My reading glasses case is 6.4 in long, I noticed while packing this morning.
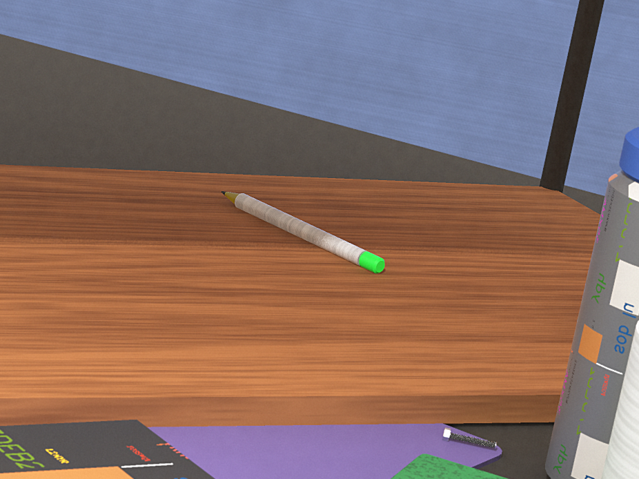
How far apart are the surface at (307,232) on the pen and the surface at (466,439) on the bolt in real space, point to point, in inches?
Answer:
I get 8.7 in.
